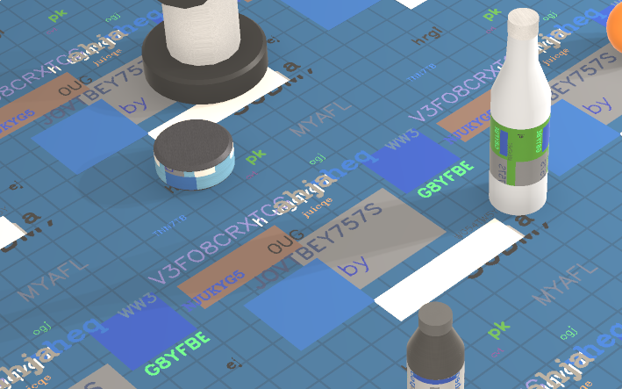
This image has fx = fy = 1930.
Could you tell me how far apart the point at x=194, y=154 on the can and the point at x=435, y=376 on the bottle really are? My estimate is 0.45 m.
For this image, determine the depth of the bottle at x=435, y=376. It's about 1.7 m away.
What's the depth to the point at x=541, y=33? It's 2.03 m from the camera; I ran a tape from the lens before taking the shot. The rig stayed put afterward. The answer is 2.03 m.
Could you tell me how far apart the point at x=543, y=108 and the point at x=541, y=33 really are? Straight line: 0.3 m.
